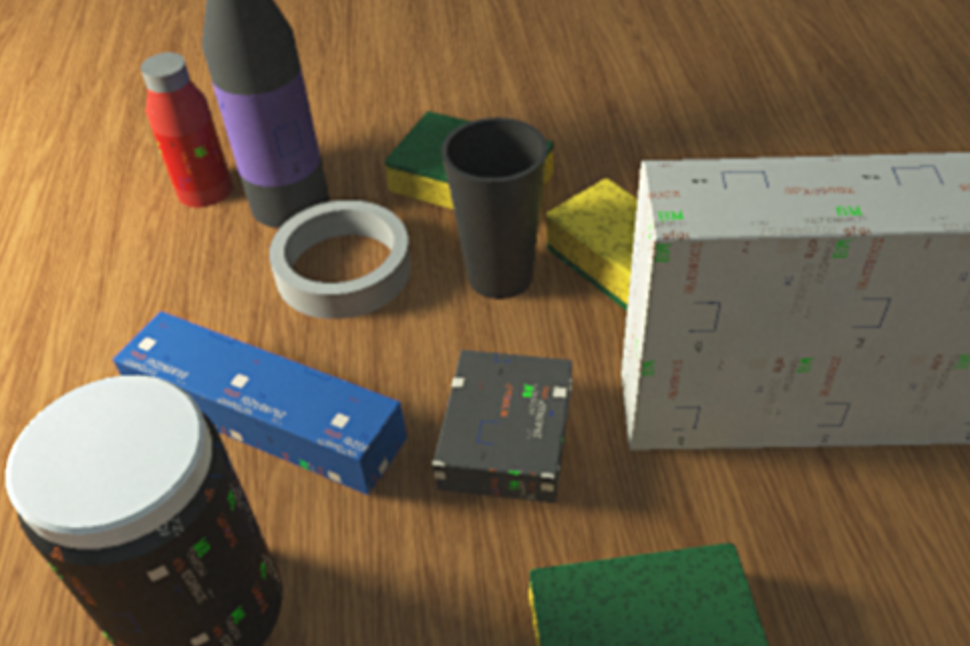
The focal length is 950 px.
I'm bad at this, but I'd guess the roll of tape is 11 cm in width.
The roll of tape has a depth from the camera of 69 cm.
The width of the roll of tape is 9 cm.
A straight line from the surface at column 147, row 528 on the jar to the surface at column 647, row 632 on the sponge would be 23 cm long.
